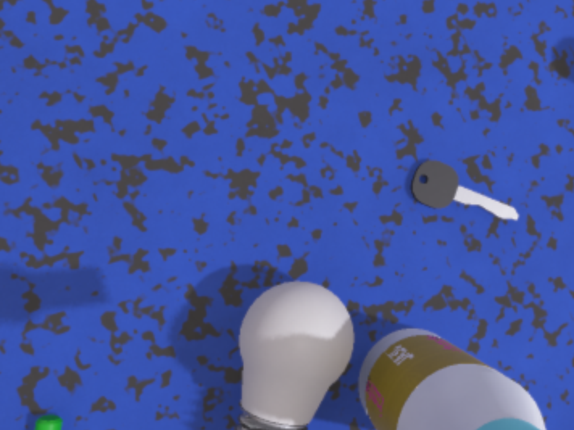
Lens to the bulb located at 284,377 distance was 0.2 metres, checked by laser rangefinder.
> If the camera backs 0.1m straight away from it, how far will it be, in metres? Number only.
0.3
